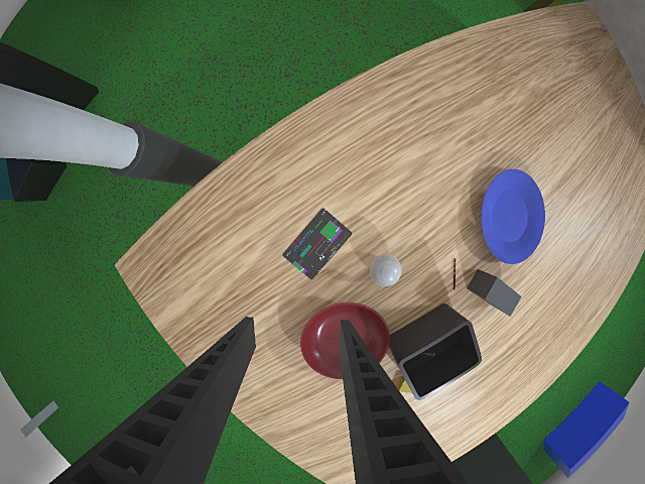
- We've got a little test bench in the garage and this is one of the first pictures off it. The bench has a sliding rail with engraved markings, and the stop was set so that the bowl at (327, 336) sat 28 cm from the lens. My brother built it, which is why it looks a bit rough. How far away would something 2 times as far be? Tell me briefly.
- It works out to 56 cm.
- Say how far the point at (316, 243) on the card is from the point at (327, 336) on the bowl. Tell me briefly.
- I get 10.5 cm.
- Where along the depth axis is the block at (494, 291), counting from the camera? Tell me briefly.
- That's 24 cm.
